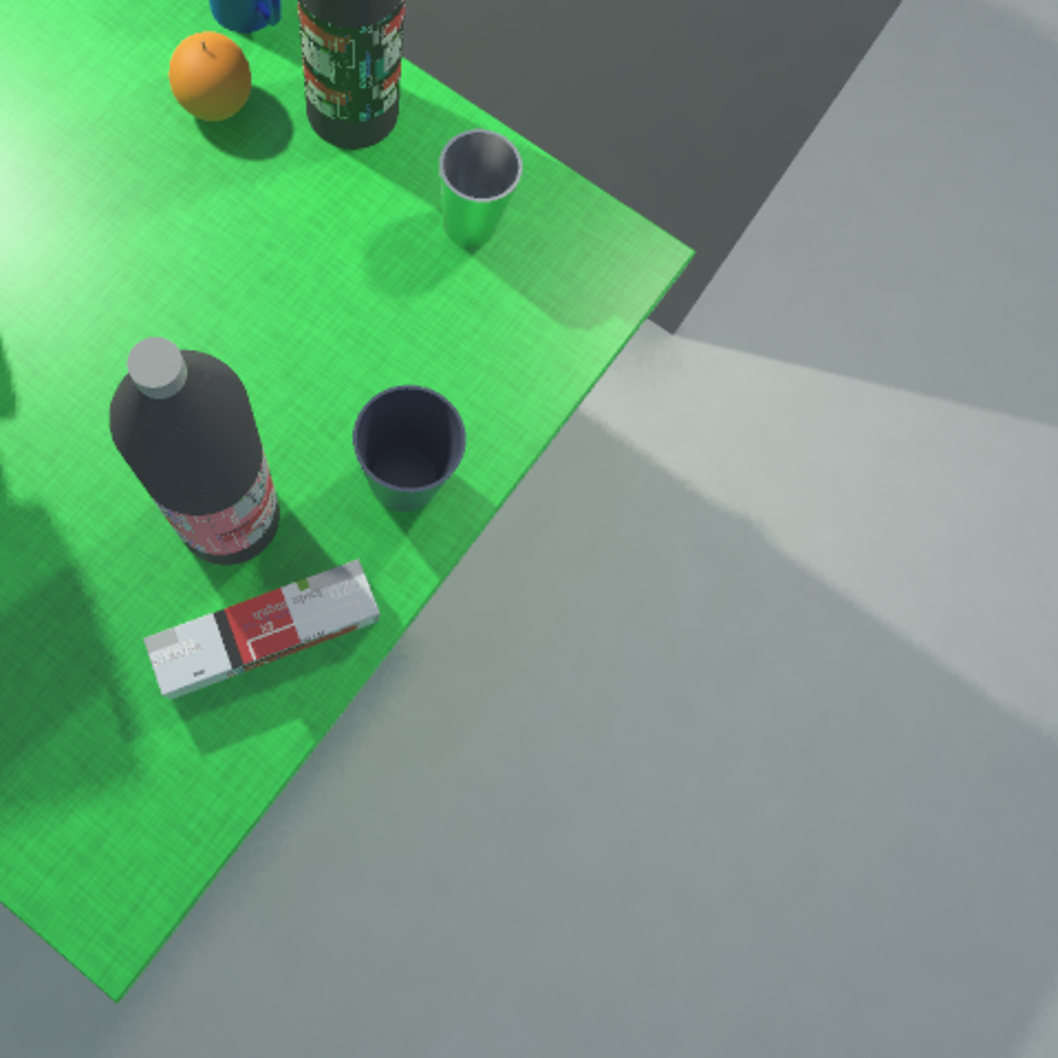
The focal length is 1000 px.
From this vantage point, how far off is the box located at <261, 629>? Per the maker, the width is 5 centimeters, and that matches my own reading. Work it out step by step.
Actual size ≈ 5.0 cm (as stated)
Edges: (251, 600), (273, 660)
Apparent size = √((273 − 251)² + (660 − 600)²) = 64 px
Distance = focal length × actual size ÷ apparent size = 1000 × 5.0 ÷ 64 = 78.1 cm
